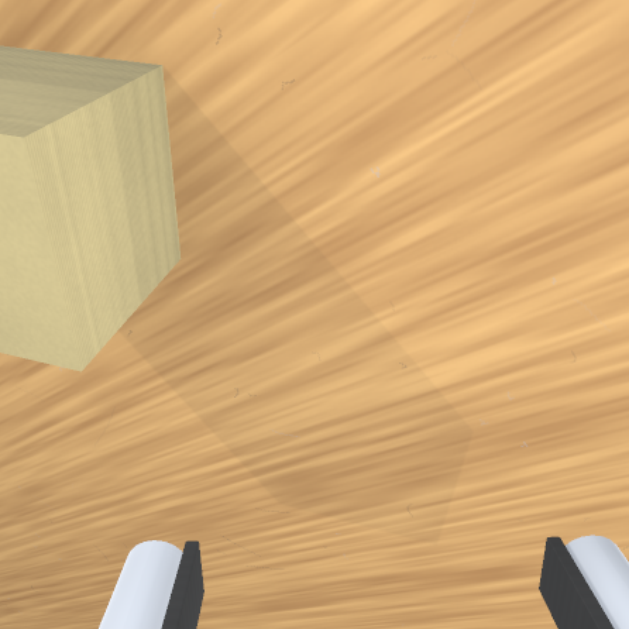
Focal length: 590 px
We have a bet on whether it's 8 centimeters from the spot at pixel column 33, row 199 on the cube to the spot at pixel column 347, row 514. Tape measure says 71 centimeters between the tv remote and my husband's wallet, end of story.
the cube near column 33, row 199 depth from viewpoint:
7 centimeters
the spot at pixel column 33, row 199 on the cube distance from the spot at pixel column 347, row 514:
11 centimeters
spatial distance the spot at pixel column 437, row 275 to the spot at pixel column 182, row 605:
7 centimeters
